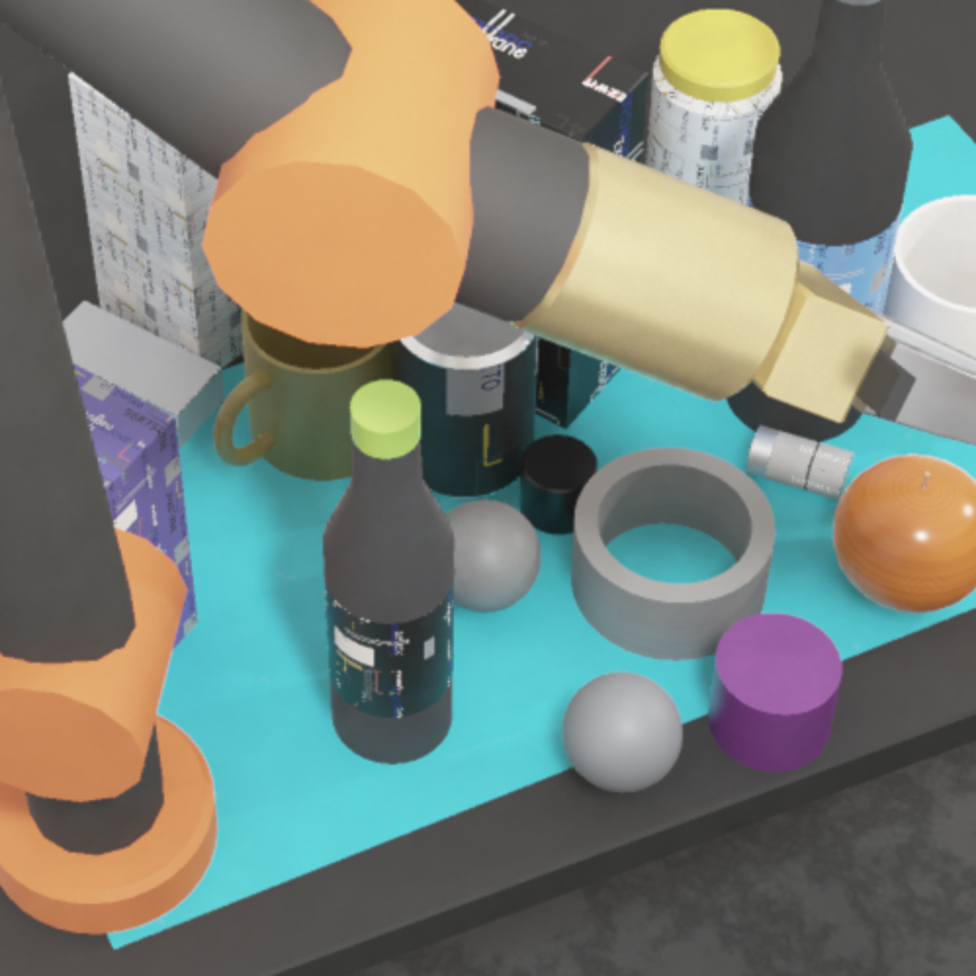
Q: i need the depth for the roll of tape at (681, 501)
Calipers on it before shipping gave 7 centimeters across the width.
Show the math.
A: True size = 7.0 cm (given)
Edges: (574, 548), (769, 560)
Size in pixels = sqrt((769 - 574)**2 + (560 - 548)**2) = 195 px
Focal length ~ 2620 px
Distance from the camera = focal length * true size / size in pixels = 2620 * 7.0 / 195 = 94.1 cm
